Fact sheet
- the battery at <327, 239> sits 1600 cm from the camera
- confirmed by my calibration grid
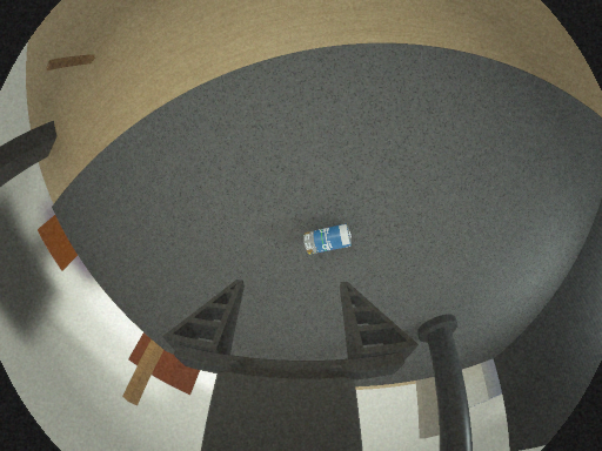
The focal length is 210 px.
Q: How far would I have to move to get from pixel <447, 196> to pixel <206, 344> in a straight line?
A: approximately 25.4 cm
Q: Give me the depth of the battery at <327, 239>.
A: That 1600 cm doesn't fit this picture. I'd estimate 21.9 cm.
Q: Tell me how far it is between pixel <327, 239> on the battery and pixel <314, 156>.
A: approximately 8.7 cm
